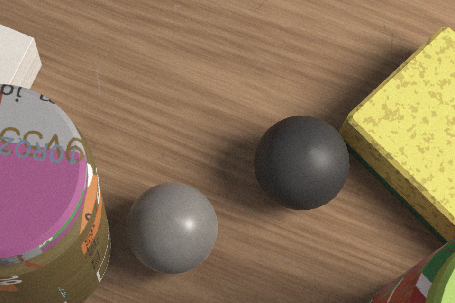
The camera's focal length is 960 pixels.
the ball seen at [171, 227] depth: 40 centimetres
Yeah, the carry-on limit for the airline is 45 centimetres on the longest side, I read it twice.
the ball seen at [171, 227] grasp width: 4 centimetres
